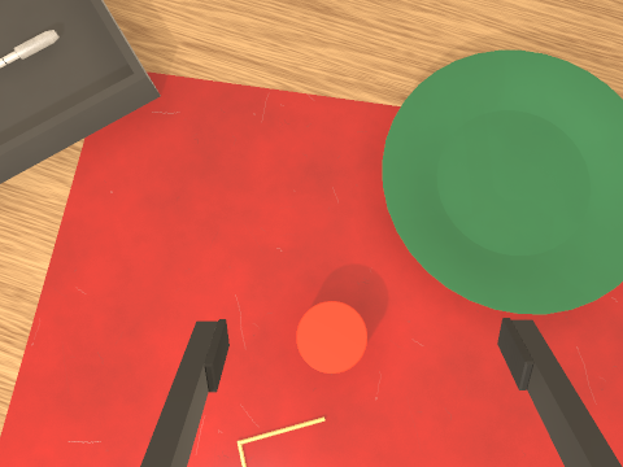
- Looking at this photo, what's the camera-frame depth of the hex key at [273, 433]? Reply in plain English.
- Depth: 365 mm.
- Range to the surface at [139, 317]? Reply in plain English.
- Maybe 391 mm.
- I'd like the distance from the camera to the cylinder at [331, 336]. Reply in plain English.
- 354 mm from the camera.
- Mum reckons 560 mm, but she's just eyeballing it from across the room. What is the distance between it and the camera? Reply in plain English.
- Looks like 354 mm.
